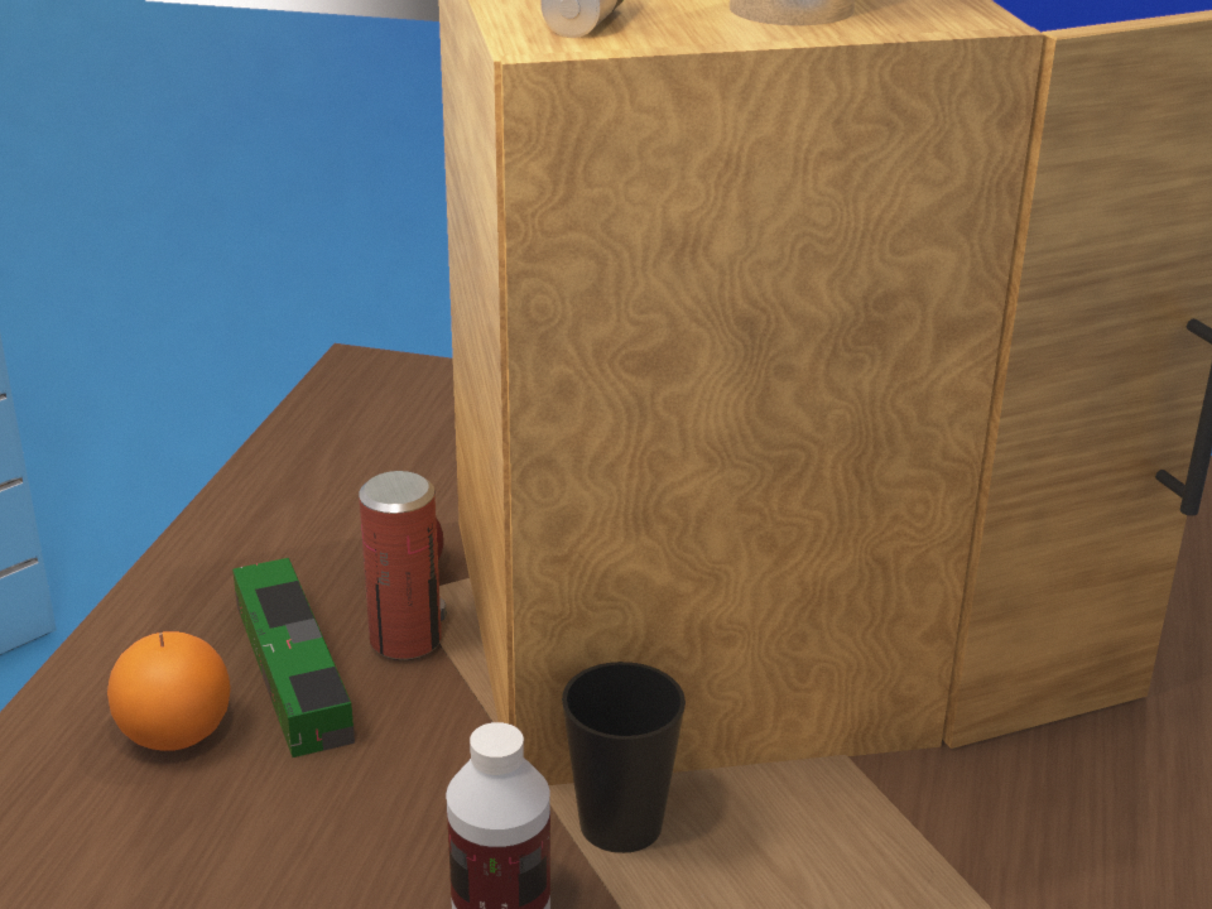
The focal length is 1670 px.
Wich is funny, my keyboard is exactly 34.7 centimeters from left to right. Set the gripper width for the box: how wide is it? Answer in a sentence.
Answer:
It's about 4.8 centimeters across.
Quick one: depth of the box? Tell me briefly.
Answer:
Approximately 116.2 centimeters.
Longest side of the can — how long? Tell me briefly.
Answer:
Roughly 14 centimeters at its longest.
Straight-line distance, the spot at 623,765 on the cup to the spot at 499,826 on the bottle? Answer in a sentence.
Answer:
It's about 9.8 centimeters.
